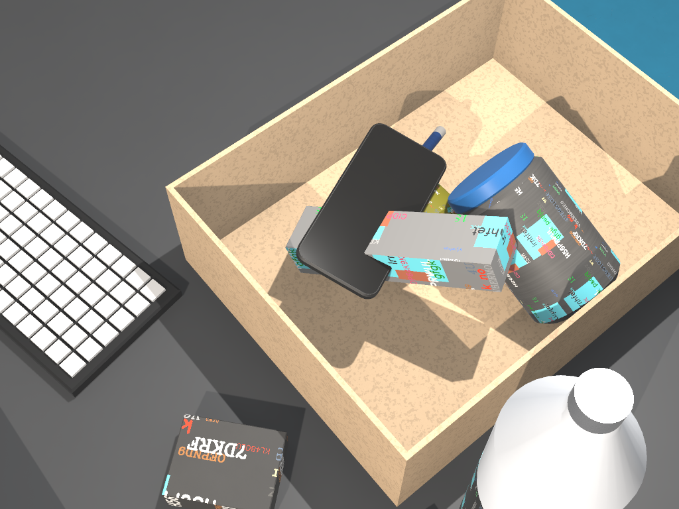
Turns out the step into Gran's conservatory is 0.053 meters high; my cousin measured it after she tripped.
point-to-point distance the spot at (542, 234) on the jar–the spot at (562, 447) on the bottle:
0.289 meters
